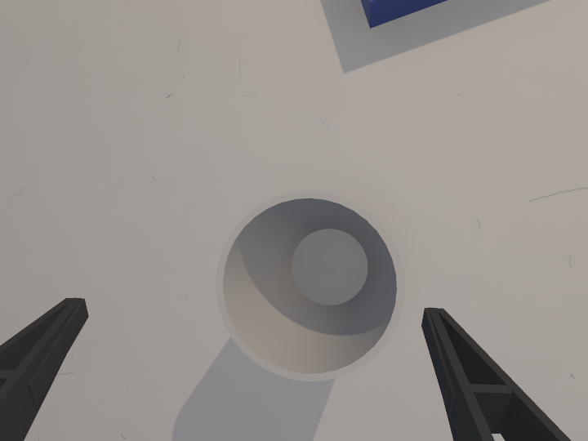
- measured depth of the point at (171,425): 323 mm.
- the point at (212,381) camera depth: 319 mm.
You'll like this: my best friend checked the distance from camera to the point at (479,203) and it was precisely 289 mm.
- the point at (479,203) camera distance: 289 mm.
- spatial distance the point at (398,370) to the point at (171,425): 144 mm.
